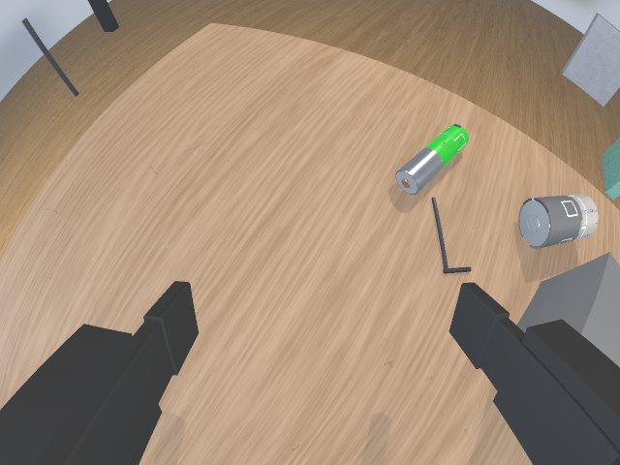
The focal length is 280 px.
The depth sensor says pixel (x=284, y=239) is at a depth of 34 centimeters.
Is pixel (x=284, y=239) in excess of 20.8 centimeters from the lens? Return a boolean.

True

